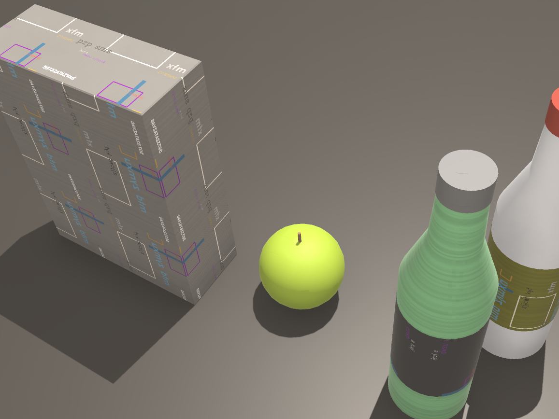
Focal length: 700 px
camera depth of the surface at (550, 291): 0.474 metres
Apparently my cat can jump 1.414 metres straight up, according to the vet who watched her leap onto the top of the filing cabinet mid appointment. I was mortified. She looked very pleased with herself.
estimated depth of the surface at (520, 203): 0.438 metres
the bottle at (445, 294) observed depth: 0.401 metres
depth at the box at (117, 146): 0.48 metres
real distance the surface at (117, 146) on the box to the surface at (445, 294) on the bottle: 0.24 metres
